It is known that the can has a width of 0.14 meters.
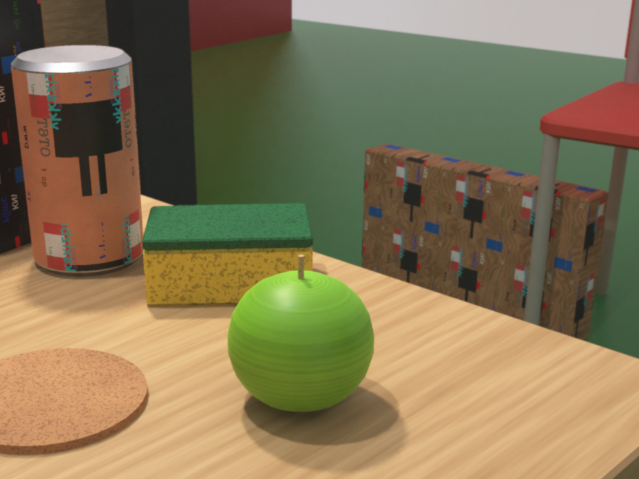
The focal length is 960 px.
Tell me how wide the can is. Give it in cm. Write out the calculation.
Real span ≈ 14.0 cm (as stated)
No estimate is needed, so the answer is 14.0 cm.
